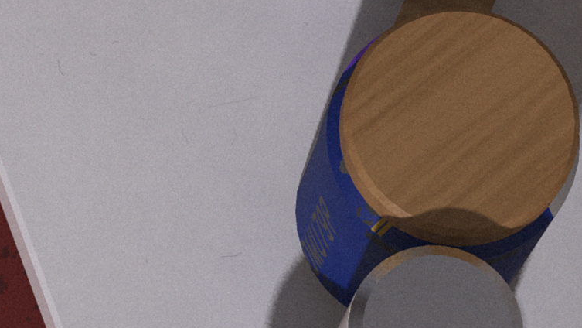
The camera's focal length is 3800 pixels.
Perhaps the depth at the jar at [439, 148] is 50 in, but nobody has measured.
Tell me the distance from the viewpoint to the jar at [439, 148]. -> about 45.7 in
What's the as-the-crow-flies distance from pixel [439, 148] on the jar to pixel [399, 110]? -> about 0.7 in
